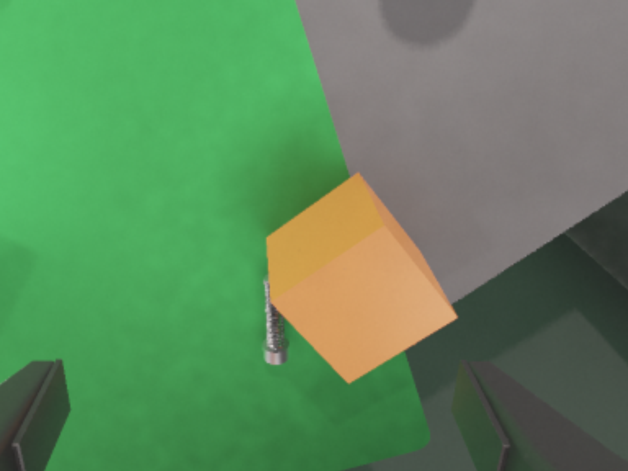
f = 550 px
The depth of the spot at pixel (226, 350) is 264 mm.
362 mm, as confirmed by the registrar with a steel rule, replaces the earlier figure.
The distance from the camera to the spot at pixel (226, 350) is 362 mm.
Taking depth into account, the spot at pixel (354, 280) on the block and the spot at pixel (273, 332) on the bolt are 95 mm apart.
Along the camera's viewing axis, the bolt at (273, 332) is 343 mm out.
